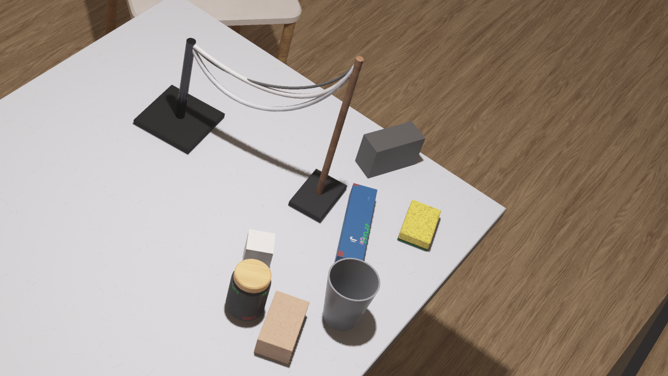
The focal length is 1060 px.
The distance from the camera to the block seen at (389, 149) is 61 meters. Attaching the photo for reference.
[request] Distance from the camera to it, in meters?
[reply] 61 meters can't be right. It looks like about 2.02 meters.
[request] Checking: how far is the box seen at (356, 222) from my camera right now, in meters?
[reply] 1.92 meters.
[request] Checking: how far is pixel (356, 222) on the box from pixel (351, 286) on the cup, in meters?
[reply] 0.15 meters.
